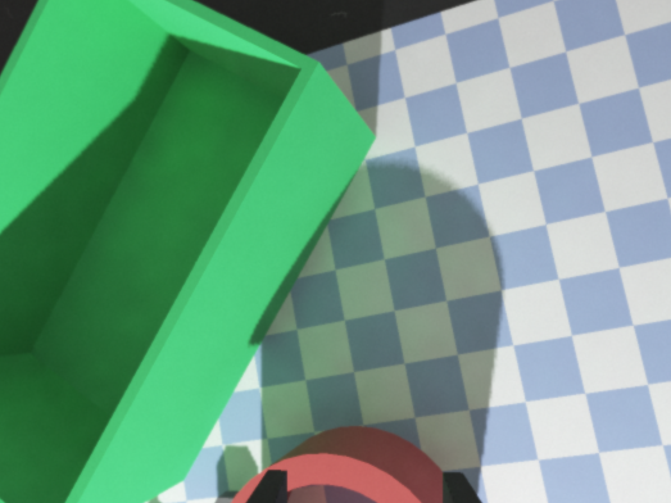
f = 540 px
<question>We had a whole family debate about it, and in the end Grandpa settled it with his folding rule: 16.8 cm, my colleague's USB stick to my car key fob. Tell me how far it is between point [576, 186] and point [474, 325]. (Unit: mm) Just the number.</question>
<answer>75</answer>
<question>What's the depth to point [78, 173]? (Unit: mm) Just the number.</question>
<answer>271</answer>
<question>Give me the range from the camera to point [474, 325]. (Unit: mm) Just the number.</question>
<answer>240</answer>
